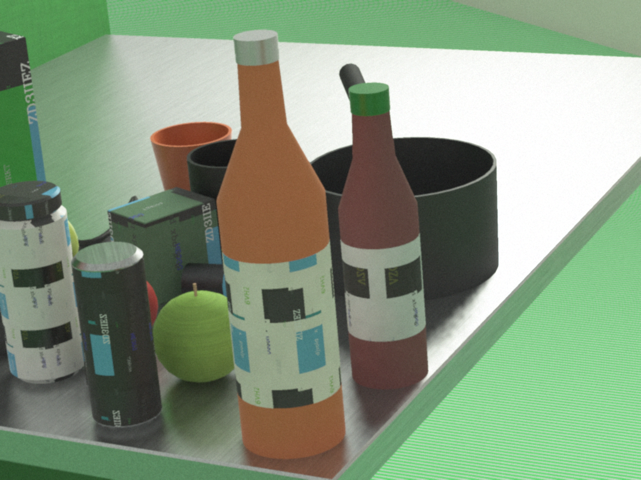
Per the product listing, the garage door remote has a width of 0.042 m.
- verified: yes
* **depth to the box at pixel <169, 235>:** 1.58 m
